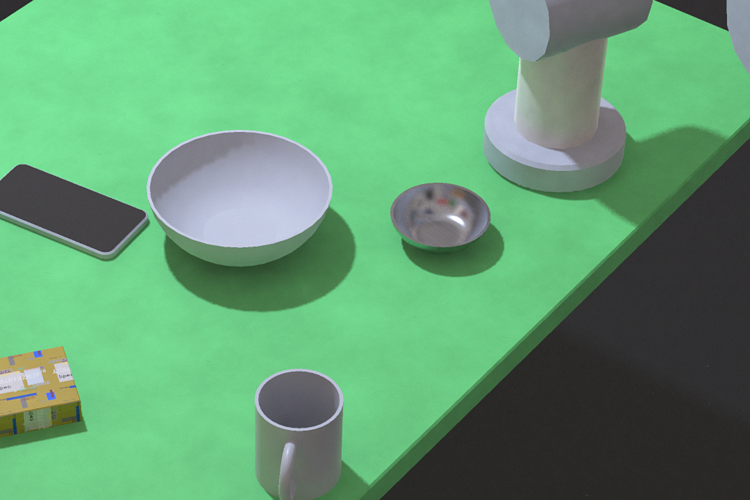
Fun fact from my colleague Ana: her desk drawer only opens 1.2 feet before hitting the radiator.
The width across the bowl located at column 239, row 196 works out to 0.6 feet.
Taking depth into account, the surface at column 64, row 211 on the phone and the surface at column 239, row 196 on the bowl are 0.6 feet apart.
